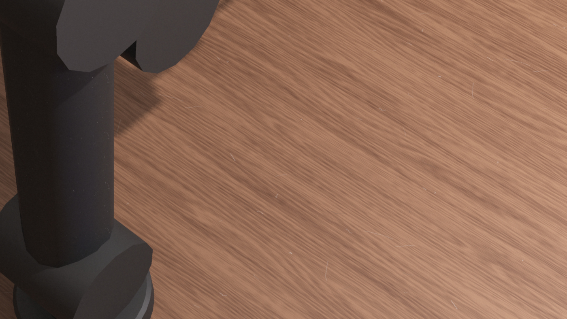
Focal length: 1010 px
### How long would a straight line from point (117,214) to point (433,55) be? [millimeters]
391 mm

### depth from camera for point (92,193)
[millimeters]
764 mm

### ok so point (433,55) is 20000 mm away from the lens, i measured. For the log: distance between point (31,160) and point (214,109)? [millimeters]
377 mm

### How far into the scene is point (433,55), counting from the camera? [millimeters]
Roughly 1125 mm. The 20000 mm figure must have the wrong number or unit.

